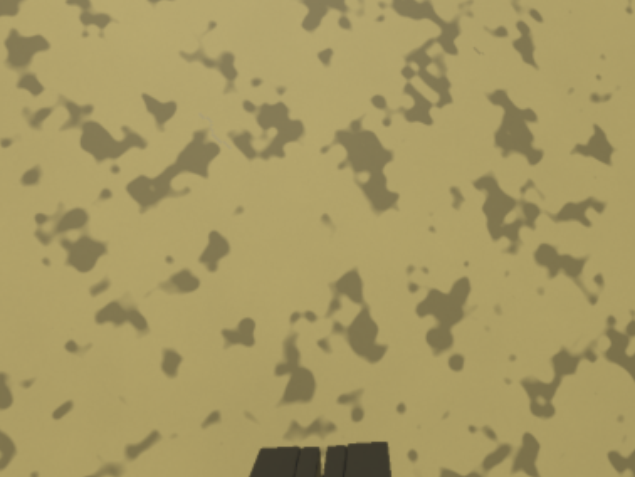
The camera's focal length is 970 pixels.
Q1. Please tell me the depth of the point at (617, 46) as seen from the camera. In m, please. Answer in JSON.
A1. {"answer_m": 0.269}

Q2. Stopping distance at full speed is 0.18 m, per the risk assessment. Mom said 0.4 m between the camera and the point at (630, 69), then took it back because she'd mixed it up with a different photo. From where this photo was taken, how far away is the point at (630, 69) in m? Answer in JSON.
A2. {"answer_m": 0.268}

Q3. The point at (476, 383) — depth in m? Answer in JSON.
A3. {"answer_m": 0.239}

